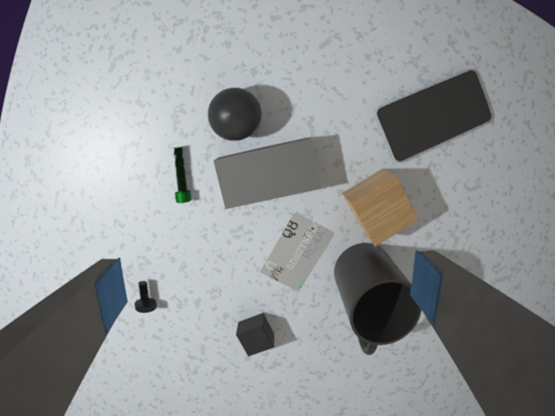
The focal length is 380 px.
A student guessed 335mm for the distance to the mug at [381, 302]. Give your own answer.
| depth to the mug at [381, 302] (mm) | 428 |
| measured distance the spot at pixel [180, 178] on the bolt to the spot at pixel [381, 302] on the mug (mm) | 275 |
